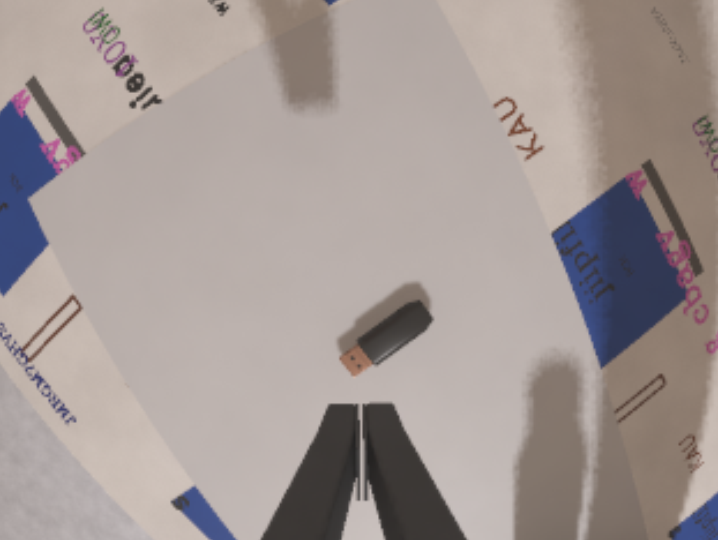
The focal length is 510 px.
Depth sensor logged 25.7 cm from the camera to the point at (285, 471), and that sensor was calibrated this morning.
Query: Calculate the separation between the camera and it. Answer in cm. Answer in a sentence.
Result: The camera sees the point at (285, 471) at a depth of 25.7 cm.
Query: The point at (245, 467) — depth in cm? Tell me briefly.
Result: The scene depth at the point at (245, 467) is 25.6 cm.
